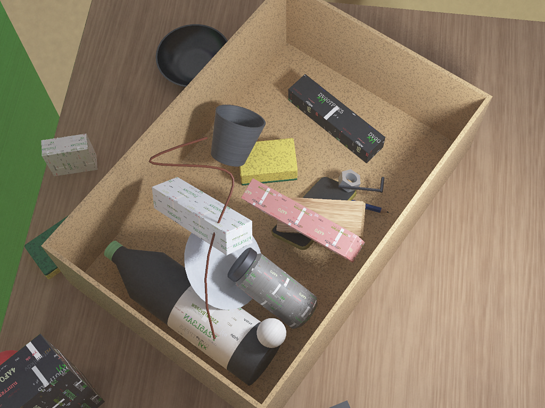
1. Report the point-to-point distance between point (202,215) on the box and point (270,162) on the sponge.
235 millimetres
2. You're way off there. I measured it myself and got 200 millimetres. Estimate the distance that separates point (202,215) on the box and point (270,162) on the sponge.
200 millimetres
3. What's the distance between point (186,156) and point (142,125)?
90 millimetres
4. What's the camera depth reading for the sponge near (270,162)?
1144 millimetres
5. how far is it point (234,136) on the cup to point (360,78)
251 millimetres
